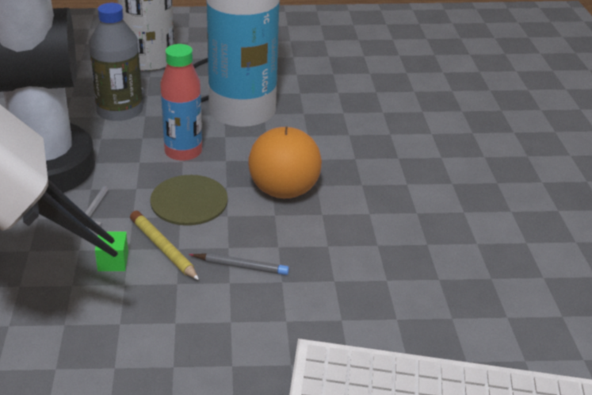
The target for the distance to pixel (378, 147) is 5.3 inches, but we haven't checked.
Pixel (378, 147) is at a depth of 39.2 inches.
